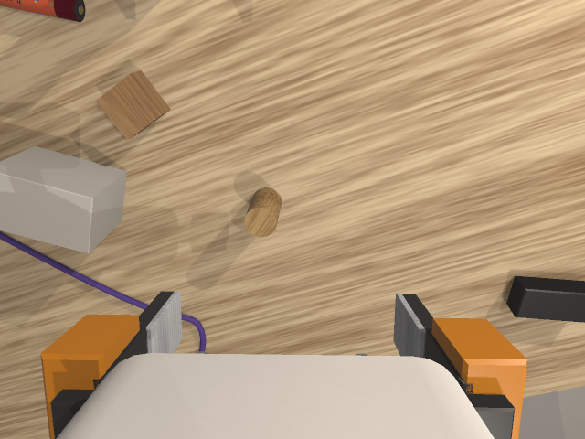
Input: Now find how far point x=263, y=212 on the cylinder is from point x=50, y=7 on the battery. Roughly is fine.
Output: around 23 cm
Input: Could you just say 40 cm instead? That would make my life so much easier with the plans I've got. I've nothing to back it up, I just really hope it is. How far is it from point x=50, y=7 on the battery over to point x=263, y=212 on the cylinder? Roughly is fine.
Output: around 23 cm
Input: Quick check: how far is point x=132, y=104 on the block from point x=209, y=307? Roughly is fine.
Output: around 22 cm
